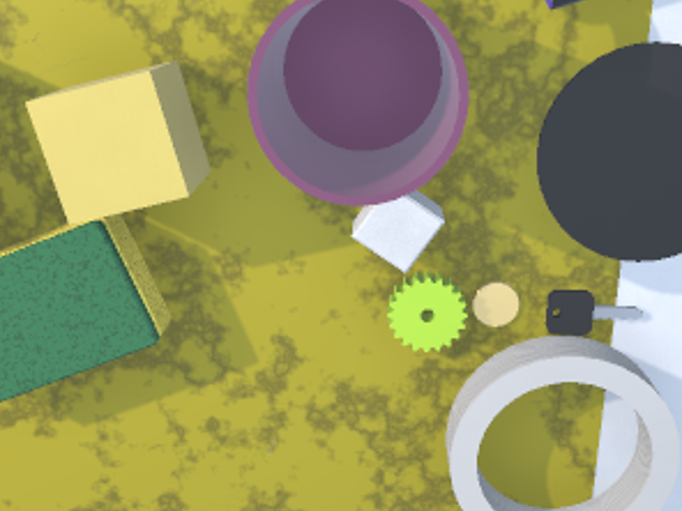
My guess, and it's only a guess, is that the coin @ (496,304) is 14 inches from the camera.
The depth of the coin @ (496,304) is 15.5 inches.
